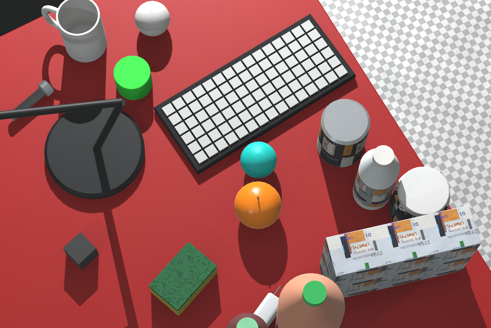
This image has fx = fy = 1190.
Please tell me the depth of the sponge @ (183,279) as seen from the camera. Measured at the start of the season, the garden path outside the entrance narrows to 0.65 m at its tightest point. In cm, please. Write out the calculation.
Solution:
True size ≈ 9.4 cm
Edge pixels: (162, 302), (204, 255)
Size in the image = √((204 − 162)² + (302 − 255)²) = 63 px
Distance = focal length × true size / size in the image = 1190 × 9.4 / 63 = 177.6 cm
